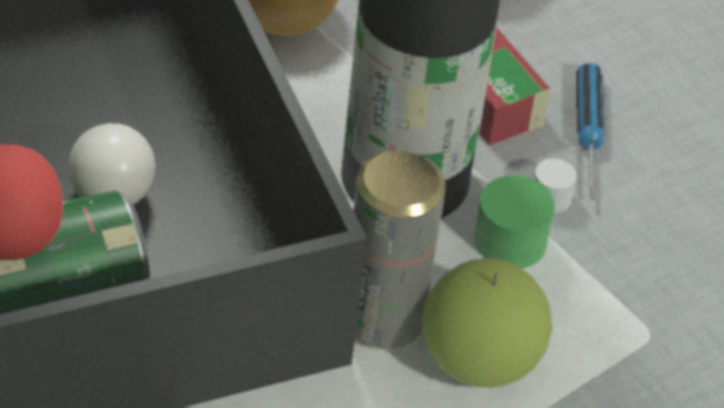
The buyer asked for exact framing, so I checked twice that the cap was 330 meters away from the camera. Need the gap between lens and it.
That 330 meters doesn't fit this picture. I'd estimate 1.5 meters.
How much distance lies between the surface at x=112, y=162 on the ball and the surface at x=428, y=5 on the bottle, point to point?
roughly 0.24 meters
